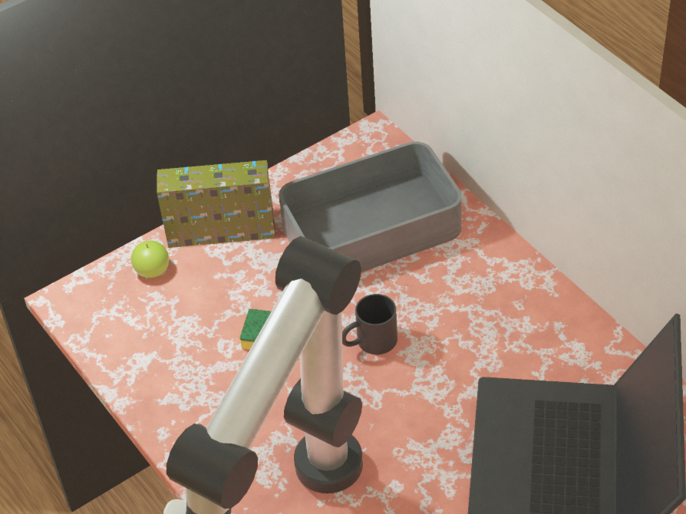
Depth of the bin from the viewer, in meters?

2.96 m.

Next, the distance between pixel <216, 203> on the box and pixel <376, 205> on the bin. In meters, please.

0.32 m.

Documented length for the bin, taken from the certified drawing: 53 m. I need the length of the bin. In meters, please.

That 53 m doesn't fit this picture. I'd estimate 0.33 m.

